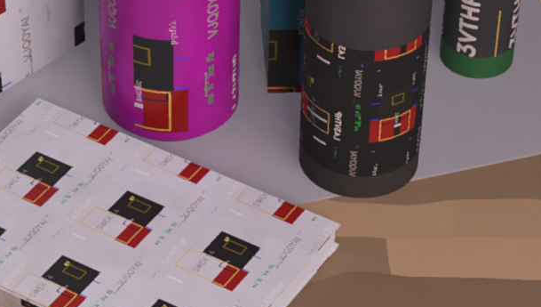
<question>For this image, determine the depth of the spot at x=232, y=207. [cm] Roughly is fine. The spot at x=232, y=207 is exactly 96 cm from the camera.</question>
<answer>96</answer>
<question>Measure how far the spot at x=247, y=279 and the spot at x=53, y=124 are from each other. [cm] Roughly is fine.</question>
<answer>14</answer>
